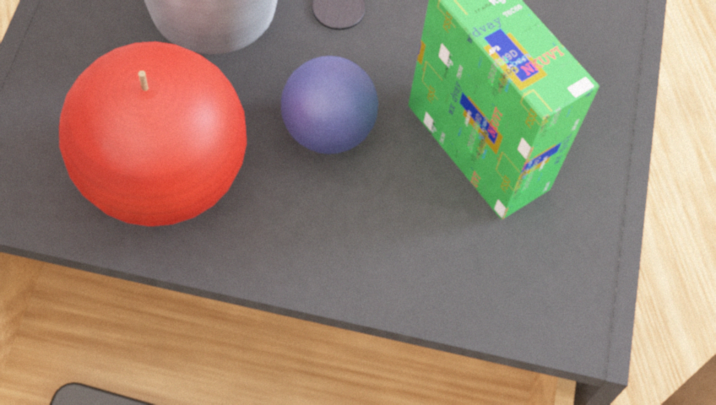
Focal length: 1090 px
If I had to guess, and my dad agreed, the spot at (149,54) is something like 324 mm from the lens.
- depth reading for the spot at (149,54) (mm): 430
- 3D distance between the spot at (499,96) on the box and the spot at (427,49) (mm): 48
